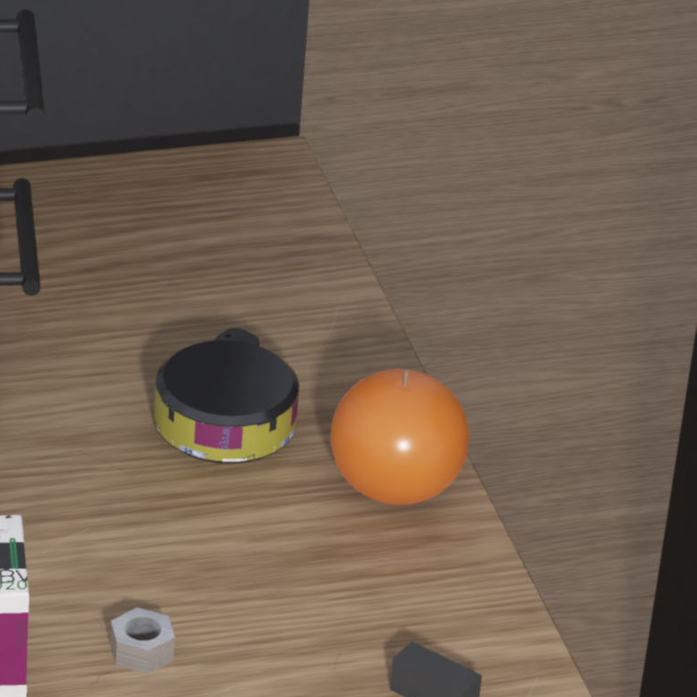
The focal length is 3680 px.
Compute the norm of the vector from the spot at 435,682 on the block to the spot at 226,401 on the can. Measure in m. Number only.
0.26
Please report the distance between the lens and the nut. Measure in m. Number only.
2.03
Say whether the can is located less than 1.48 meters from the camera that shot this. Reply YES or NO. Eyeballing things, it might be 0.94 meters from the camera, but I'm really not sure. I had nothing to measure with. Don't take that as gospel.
NO.
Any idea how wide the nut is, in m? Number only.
0.03
